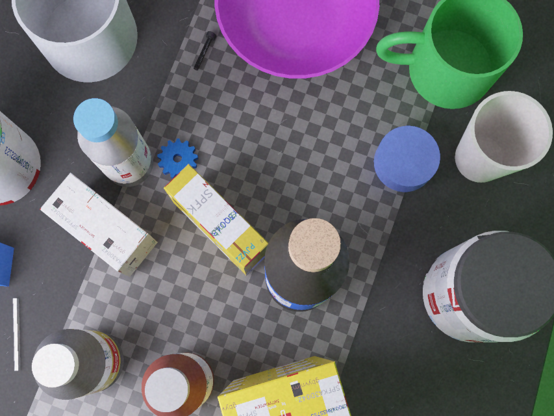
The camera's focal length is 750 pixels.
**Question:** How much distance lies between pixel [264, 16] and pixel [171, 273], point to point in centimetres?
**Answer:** 25.4 cm.

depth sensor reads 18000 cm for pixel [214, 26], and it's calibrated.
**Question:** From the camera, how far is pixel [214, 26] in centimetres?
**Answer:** Roughly 70.9 cm. The 18000 cm figure must have the wrong number or unit.

